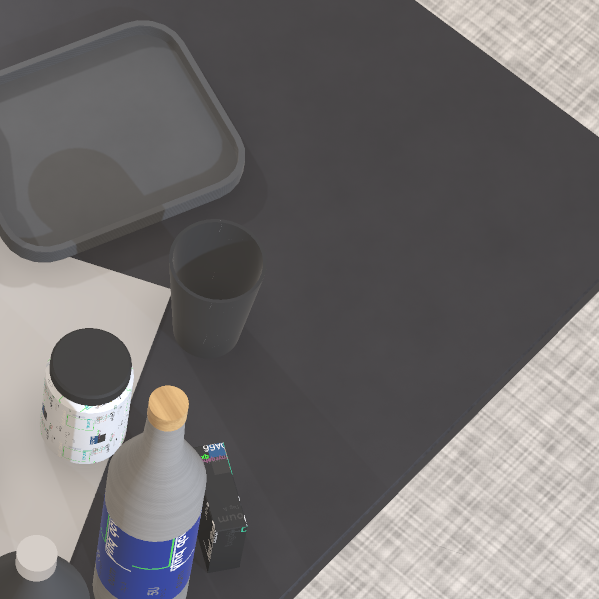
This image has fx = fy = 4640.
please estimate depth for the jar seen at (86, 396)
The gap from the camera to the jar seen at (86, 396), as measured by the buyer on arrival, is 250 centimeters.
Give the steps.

Depth = 250.0 cm, as given
There's nothing to calculate: the depth is 250.0 cm.
